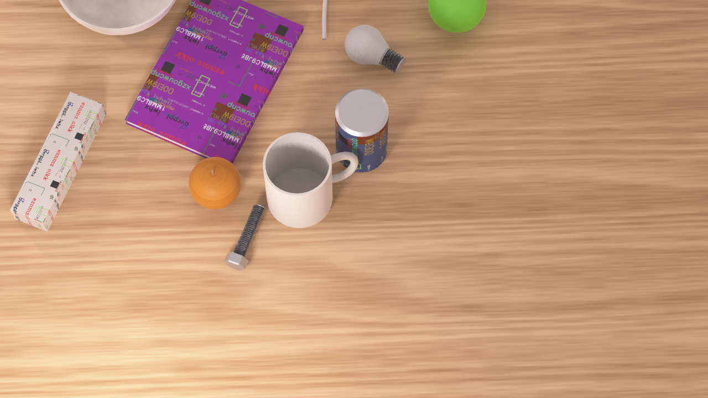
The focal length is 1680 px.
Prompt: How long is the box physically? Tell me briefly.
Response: About 0.18 m.

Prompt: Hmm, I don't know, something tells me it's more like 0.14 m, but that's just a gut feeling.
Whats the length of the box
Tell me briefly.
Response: Around 0.18 m long.

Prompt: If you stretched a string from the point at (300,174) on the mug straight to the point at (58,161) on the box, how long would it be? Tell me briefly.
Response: About 0.31 m, straight-line.

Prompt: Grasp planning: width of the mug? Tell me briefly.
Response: roughly 0.1 m

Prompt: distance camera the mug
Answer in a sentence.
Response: The mug sits about 2.15 m away.

